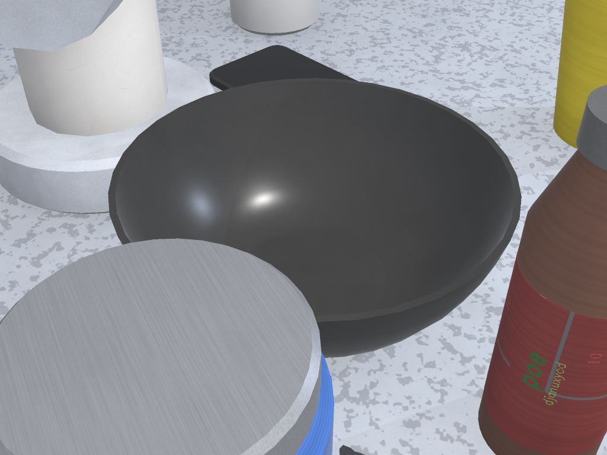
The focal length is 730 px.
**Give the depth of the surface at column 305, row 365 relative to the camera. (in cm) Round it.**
Roughly 16 cm.

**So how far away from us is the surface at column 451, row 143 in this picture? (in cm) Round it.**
Roughly 36 cm.

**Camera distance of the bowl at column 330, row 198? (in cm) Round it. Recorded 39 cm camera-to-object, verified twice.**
39 cm.

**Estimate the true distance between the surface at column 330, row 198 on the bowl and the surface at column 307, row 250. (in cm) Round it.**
Roughly 4 cm.

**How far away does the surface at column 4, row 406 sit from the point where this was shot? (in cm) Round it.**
Roughly 15 cm.

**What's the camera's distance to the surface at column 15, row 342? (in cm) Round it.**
Roughly 16 cm.

